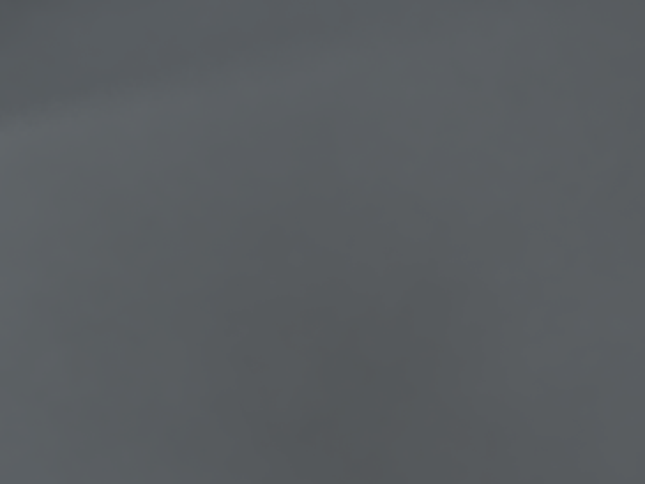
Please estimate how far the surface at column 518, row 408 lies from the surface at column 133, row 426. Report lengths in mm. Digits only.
213
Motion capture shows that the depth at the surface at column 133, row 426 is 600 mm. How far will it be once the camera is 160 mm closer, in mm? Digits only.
440
